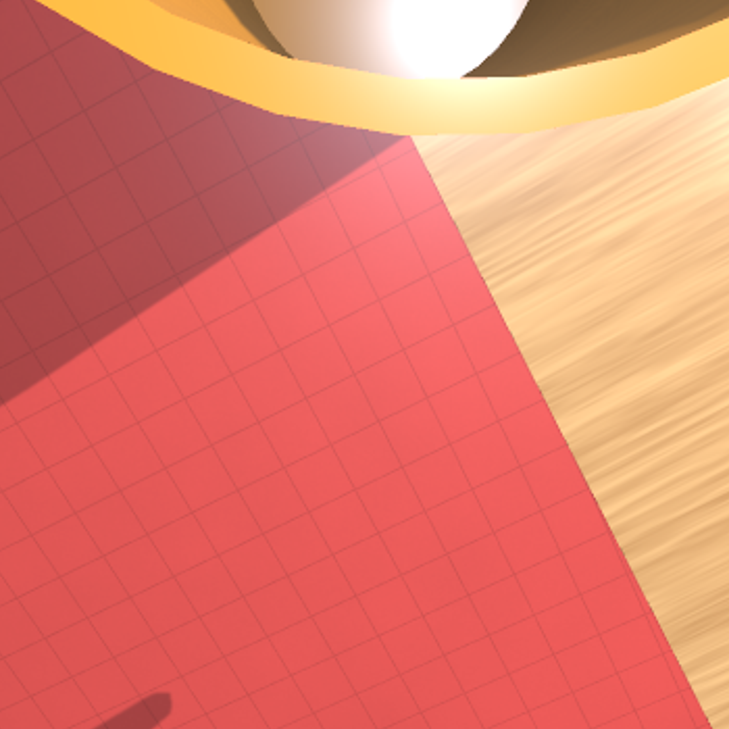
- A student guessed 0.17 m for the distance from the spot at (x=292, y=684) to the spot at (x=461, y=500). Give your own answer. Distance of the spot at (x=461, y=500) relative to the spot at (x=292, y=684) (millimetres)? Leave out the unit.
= 57
